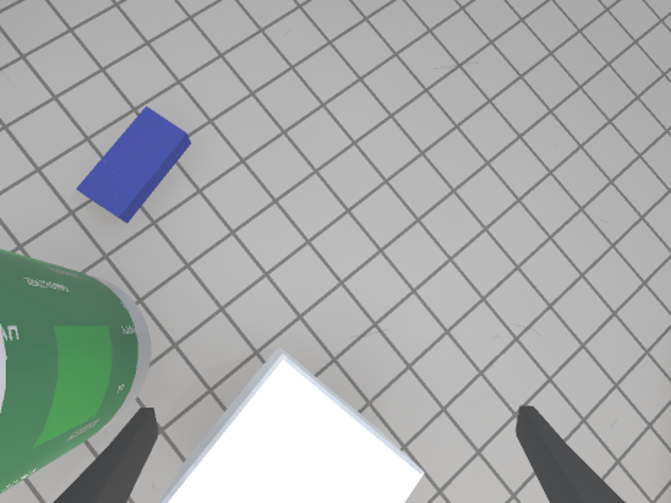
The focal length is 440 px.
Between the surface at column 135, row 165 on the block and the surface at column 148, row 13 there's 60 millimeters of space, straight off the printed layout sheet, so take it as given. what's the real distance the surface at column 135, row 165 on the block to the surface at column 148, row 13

60 millimeters

